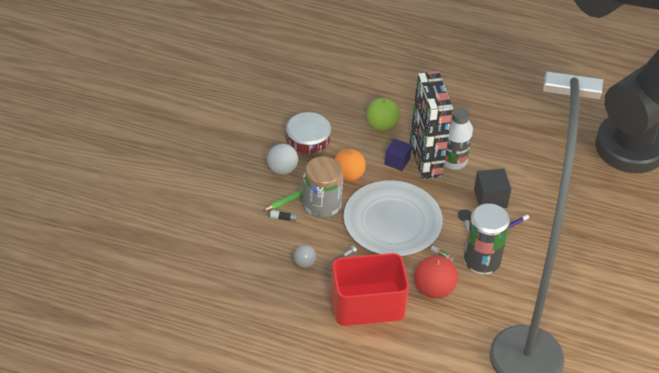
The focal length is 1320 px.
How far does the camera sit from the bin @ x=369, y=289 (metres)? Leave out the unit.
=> 2.28
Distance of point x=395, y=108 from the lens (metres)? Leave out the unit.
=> 2.51
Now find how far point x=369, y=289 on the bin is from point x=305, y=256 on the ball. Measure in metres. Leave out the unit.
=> 0.12
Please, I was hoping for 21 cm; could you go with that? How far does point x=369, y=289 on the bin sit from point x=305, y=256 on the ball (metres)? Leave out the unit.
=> 0.12
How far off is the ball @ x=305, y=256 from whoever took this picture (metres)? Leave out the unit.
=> 2.28
